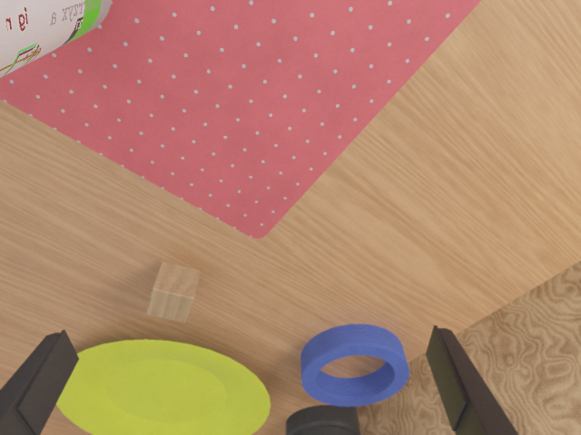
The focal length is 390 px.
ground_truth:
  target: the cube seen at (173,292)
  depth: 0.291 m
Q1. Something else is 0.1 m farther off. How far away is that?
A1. 0.391 m

